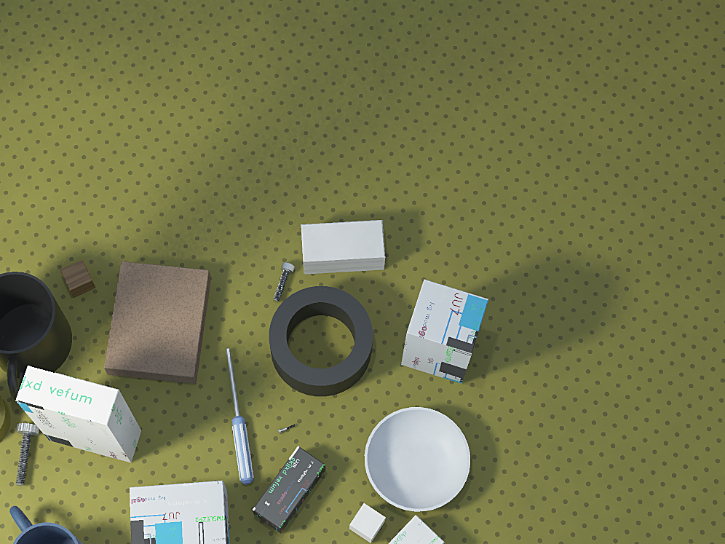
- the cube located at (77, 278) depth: 5.3 feet
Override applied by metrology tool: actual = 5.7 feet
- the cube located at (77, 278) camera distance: 5.7 feet
